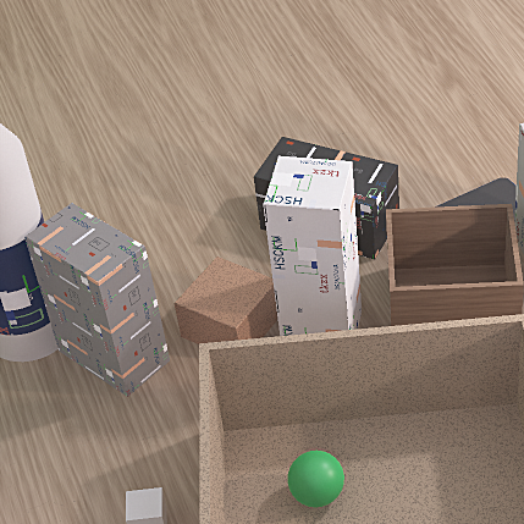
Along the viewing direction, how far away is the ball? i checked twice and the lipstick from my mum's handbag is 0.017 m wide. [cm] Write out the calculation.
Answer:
True size: about 5.0 cm
Edges: (287, 478), (343, 478)
Apparent size = 343 - 287 = 56 px
Focal length: about 1380 px
Distance from the camera = focal length * true size / apparent size = 1380 * 5.0 / 56 = 123.2 cm
